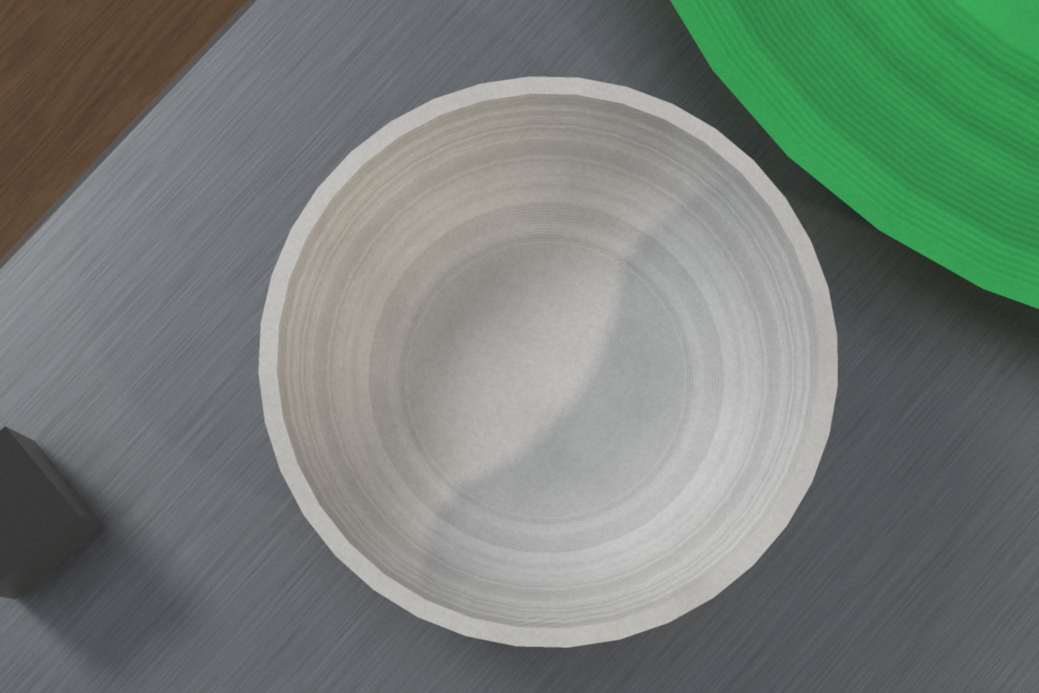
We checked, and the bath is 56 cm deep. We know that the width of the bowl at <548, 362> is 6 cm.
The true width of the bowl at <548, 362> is 6 cm.
